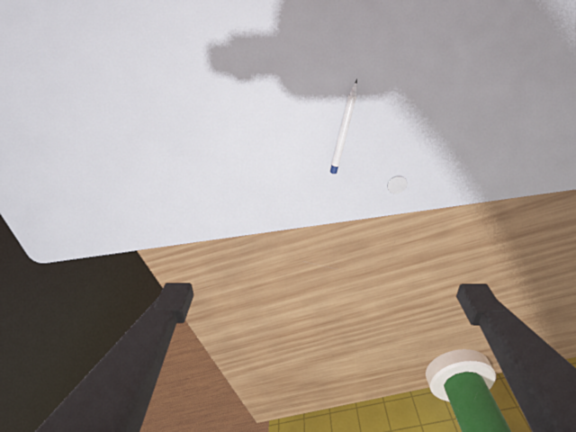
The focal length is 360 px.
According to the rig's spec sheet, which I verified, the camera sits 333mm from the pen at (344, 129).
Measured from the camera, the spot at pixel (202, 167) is 360mm away.
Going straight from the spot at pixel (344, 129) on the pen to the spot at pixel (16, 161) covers 327mm.
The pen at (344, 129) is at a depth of 333mm.
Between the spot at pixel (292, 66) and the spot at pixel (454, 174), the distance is 197mm.
